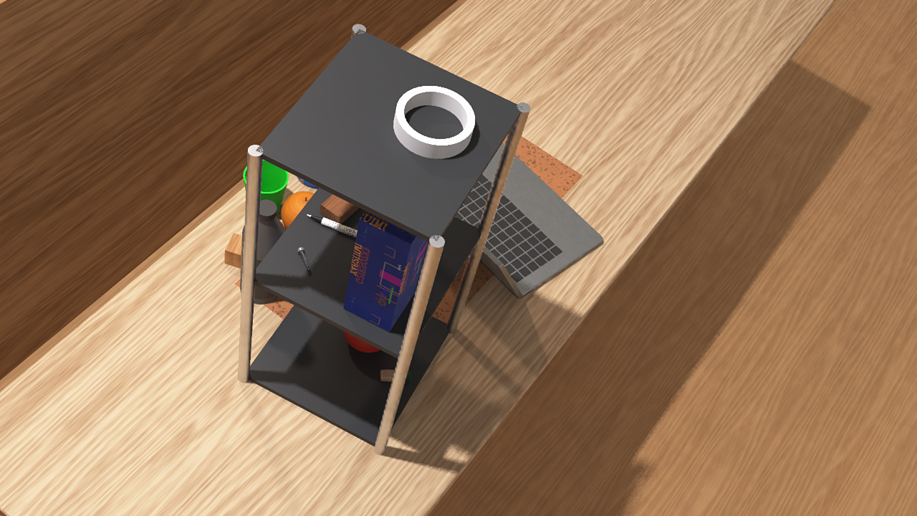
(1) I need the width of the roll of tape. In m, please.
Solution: Close to 0.09 m.
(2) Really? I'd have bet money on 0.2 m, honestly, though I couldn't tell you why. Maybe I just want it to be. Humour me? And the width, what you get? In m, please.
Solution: Probably around 0.09 m.
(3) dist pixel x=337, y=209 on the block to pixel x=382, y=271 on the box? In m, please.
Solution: I get 0.2 m.
